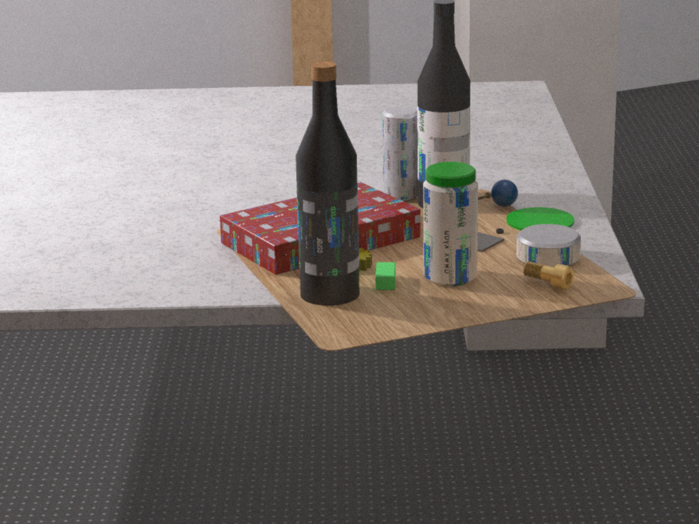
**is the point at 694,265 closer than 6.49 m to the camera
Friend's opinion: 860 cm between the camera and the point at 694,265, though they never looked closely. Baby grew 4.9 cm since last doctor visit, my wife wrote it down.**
Yes

